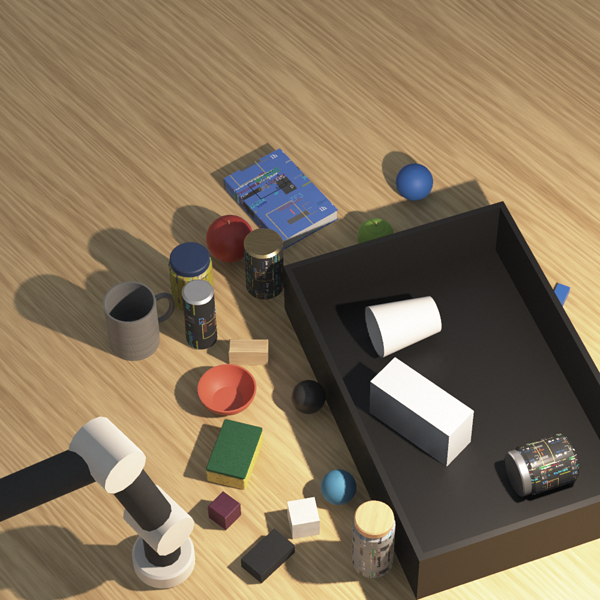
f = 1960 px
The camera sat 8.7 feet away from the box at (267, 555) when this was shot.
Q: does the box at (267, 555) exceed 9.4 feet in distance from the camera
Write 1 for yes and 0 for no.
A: 0
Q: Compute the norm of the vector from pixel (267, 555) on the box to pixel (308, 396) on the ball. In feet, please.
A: 0.8 feet.
